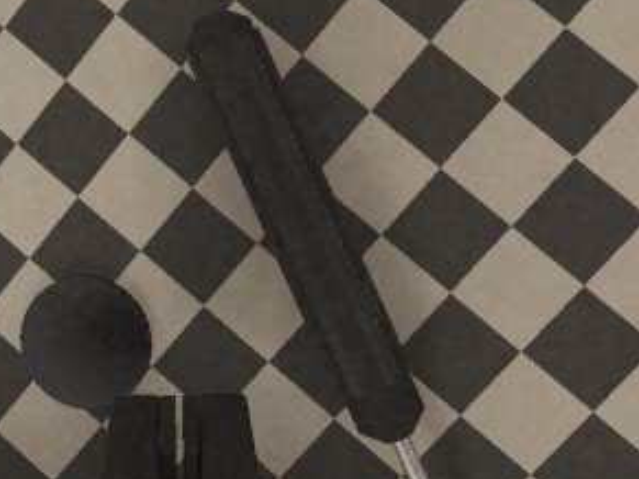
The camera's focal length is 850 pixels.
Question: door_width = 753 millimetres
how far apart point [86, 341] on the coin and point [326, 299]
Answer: ~46 millimetres

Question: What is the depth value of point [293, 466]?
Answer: ~159 millimetres

